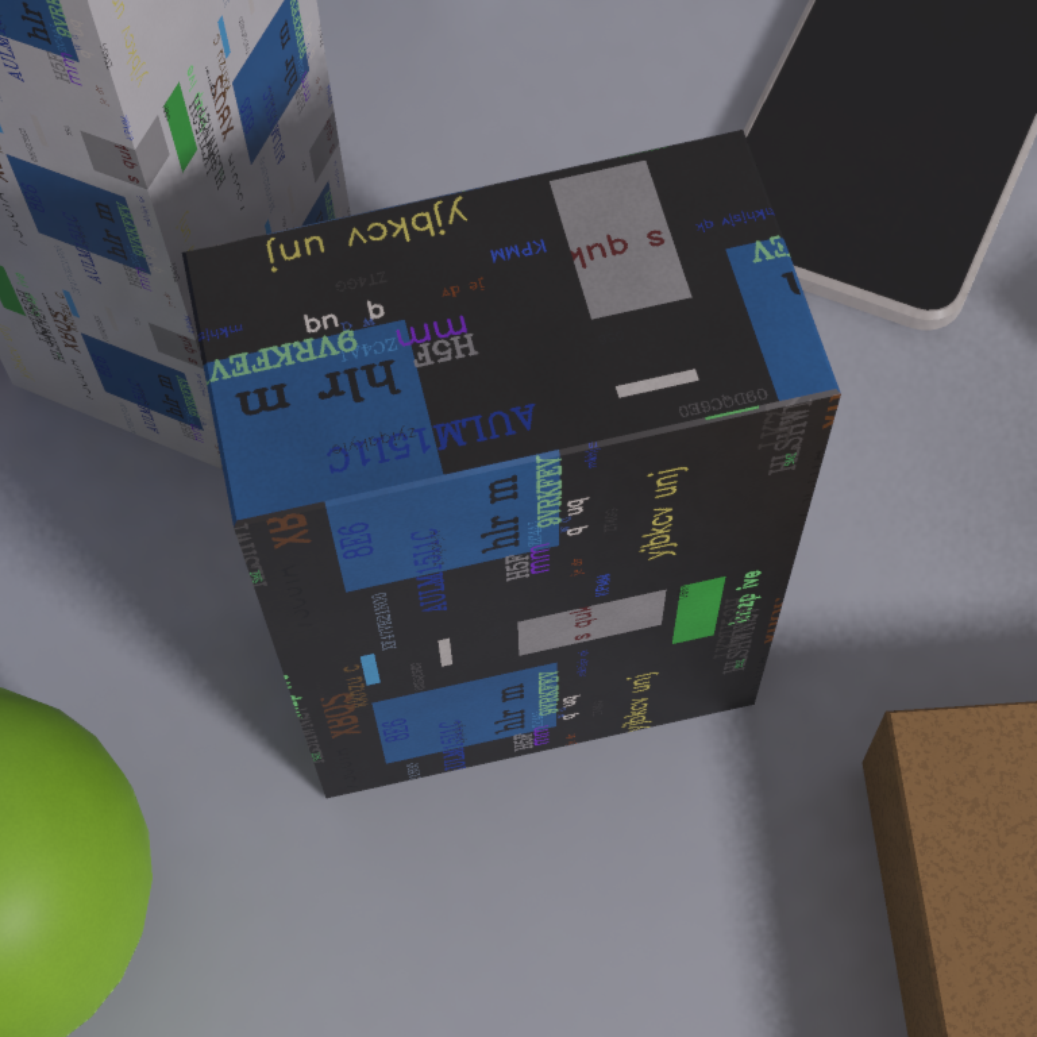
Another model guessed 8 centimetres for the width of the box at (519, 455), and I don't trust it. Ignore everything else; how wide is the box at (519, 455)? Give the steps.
Distance ≈ 31.7 cm
Edge pixels: (235, 529), (841, 396)
Size in the image = √((841 - 235)² + (529 - 396)²) = 620 px
Focal length ≈ 1870 px
Actual size = distance · size in the image / focal length = 31.7 · 620 / 1870 = 10.5 cm
